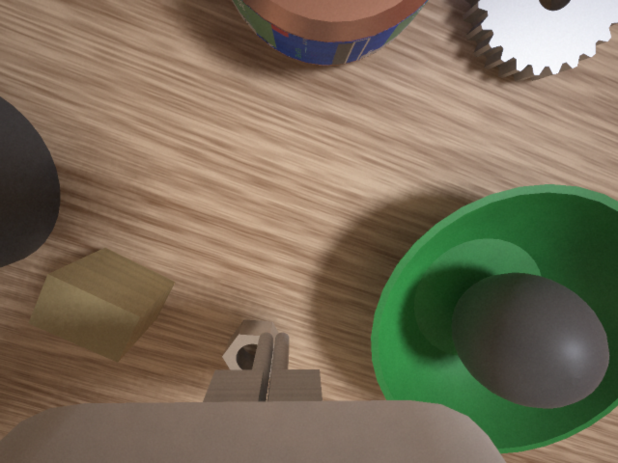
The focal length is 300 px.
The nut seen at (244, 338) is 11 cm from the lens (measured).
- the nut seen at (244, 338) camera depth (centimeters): 11
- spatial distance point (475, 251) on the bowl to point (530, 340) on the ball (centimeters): 4
